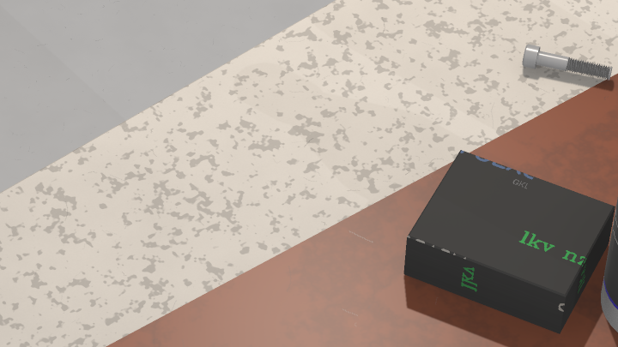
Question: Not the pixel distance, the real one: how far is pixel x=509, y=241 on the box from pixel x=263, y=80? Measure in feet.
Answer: 0.6

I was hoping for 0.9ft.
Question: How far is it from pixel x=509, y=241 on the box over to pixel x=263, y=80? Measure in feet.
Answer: 0.6

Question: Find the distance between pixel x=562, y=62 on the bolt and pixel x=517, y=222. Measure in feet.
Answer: 0.5

